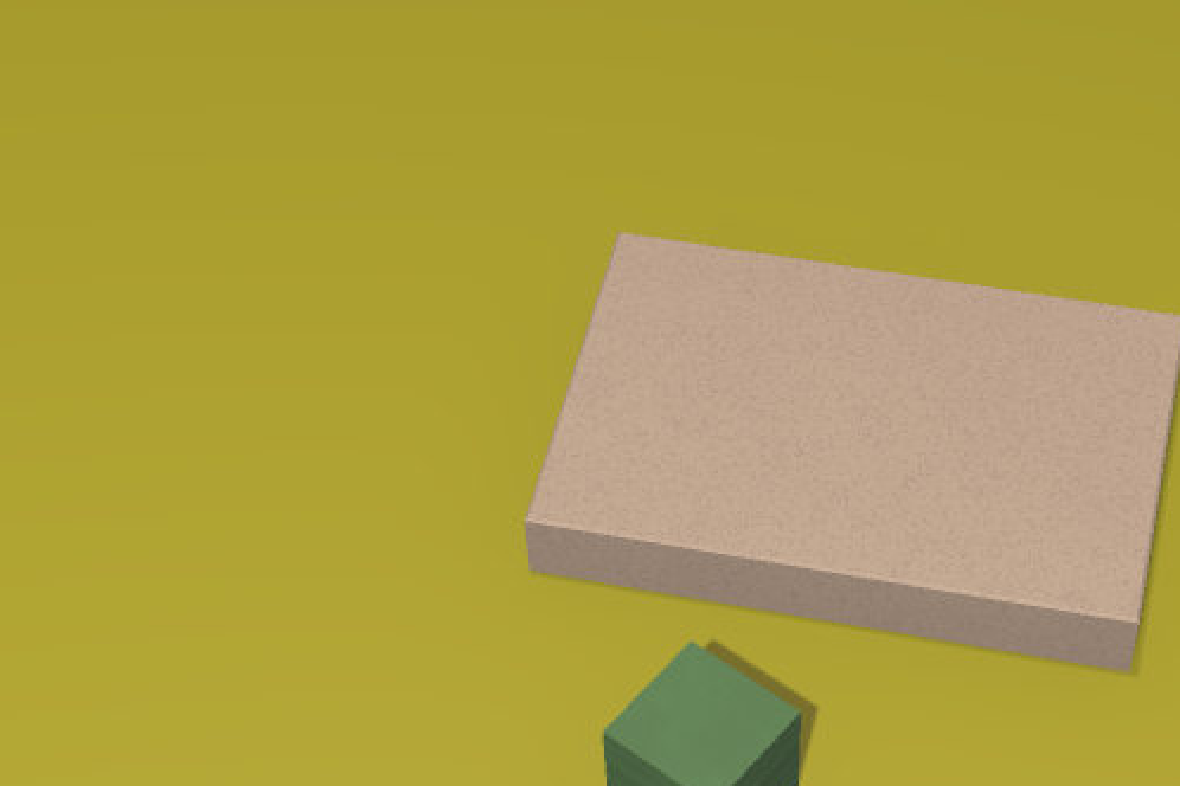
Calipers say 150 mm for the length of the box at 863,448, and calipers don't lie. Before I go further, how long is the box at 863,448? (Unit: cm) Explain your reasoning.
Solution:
Actual size = 15.0 cm (as stated)
There's nothing to calculate: the length is 15.0 cm.
